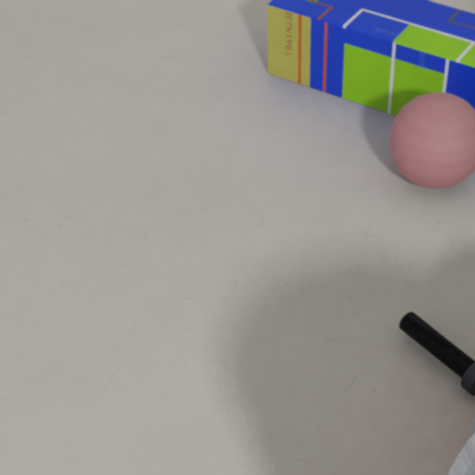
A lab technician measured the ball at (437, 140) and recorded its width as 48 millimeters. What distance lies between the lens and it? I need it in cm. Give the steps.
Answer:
True size ≈ 4.8 cm (given)
Endpoints: (403, 174), (471, 106)
Apparent size = √((471 - 403)² + (174 - 106)²) = 96 px
Focal length ≈ 1090 px
Depth = focal length × true size / apparent size = 1090 × 4.8 / 96 = 54.5 cm
